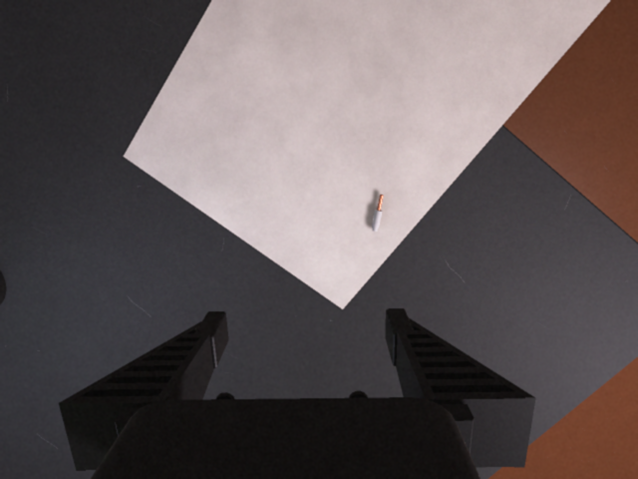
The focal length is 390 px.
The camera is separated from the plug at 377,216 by 43.3 centimetres.
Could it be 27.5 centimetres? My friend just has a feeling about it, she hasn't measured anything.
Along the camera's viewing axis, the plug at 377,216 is 43.3 centimetres out.
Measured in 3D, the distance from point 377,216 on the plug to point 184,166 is 22 centimetres.
